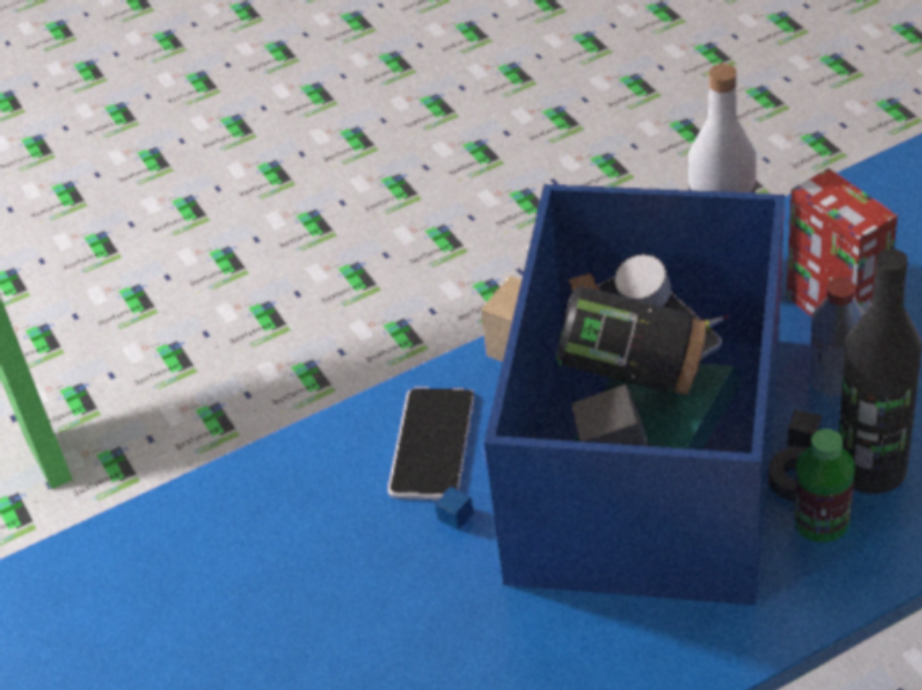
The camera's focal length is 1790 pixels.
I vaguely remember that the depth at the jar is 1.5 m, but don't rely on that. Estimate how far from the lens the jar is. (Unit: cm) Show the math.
Physical size ~ 8.2 cm
Opposite edges: (621, 381), (642, 302)
Apparent size = sqrt((642 - 621)**2 + (381 - 302)**2) = 82 px
Depth = focal length * physical size / apparent size = 1790 * 8.2 / 82 = 179.0 cm
